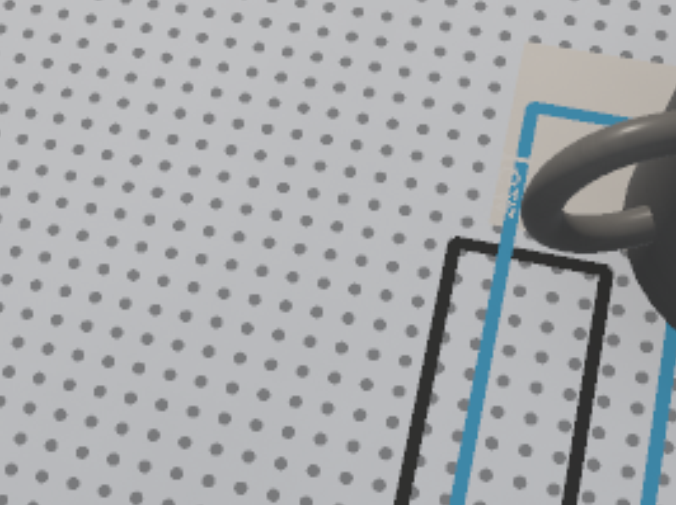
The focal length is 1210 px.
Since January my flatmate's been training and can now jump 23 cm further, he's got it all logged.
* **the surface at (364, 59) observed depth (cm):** 37
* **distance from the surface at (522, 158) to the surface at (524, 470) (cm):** 9.2
